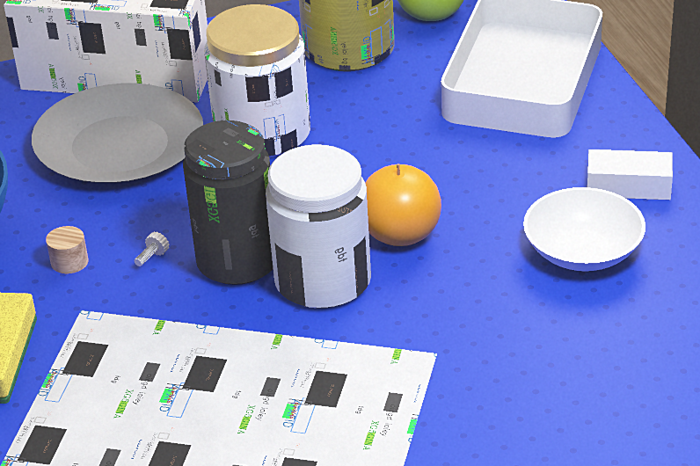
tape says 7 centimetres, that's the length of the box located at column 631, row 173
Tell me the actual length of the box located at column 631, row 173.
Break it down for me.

Actual span ≈ 7.0 cm (as stated)
So the length is 7.0 cm.
